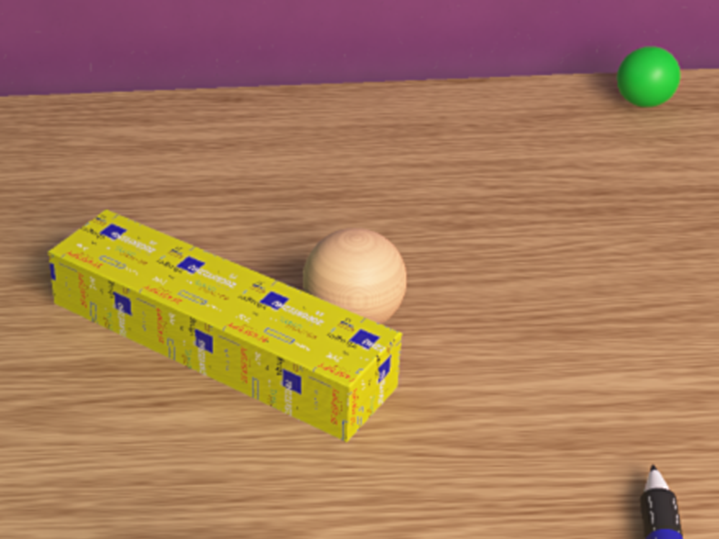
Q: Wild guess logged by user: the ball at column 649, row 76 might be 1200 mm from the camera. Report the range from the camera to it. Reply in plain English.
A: The range from the camera to the ball at column 649, row 76 is 898 mm.
